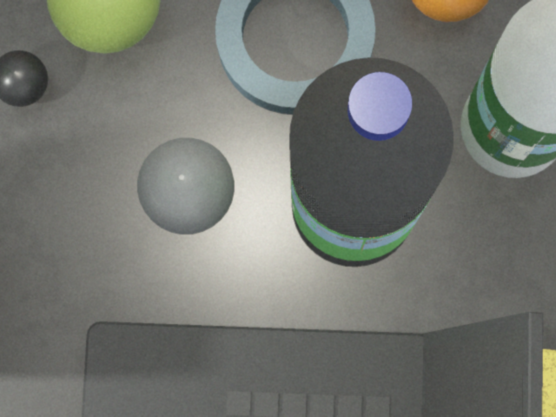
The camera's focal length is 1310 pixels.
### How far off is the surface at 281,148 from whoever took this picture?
937 millimetres.

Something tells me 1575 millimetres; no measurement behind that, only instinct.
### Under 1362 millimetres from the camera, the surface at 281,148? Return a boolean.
True

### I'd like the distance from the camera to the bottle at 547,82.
726 millimetres.

